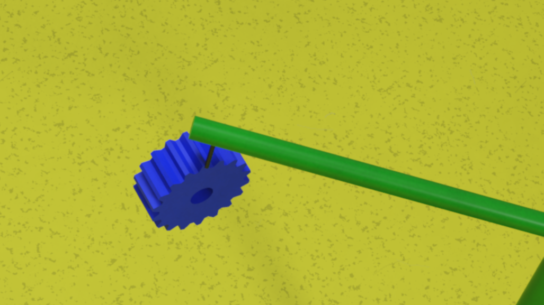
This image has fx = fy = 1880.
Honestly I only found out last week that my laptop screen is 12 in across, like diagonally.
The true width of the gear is 1.3 in.
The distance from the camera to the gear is 23.6 in.
